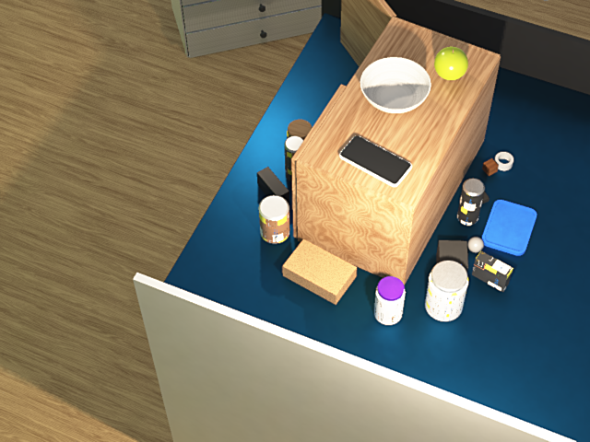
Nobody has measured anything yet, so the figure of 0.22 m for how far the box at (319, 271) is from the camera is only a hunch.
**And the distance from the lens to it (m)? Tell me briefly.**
Seen from the camera, the box at (319, 271) lies at a depth of 2.72 m.

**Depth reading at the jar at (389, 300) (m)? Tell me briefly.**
The camera sees the jar at (389, 300) at a depth of 2.59 m.

